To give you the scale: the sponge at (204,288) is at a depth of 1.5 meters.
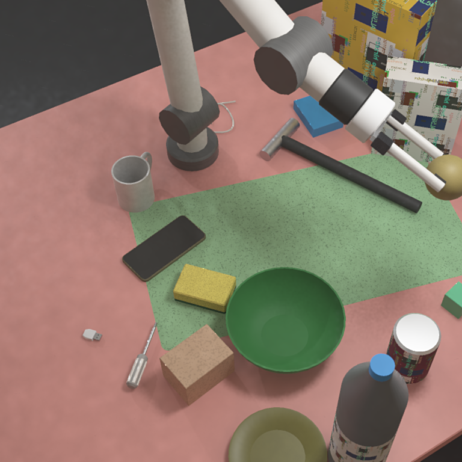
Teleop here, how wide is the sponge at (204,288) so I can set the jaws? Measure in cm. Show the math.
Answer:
Depth = 150.0 cm (your figure)
Edge pixels: (199, 306), (209, 270)
Apparent span = √((209 − 199)² + (306 − 270)²) = 37 px
Focal length ≈ 770 px
Physical span = depth × apparent span ÷ focal length = 150.0 × 37 ÷ 770 = 7.2 cm
